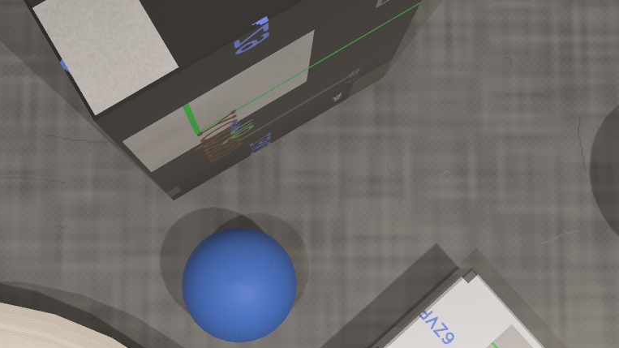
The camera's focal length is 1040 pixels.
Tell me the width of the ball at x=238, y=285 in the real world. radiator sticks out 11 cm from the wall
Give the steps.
Distance from the camera ≈ 35.2 cm
Opposite edges: (182, 284), (296, 284)
Apparent size = 296 - 182 = 114 px
Physical size = distance from the camera × apparent size / focal length = 35.2 × 114 / 1040 = 3.9 cm
